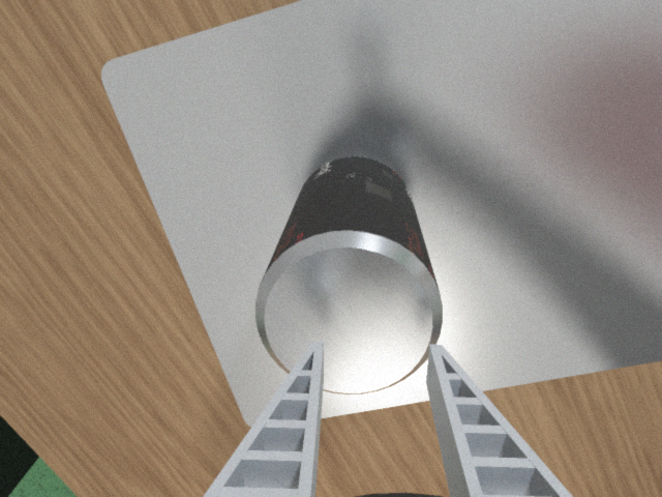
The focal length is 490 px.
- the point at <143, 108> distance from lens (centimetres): 27
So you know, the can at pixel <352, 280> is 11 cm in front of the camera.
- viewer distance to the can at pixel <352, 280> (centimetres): 11
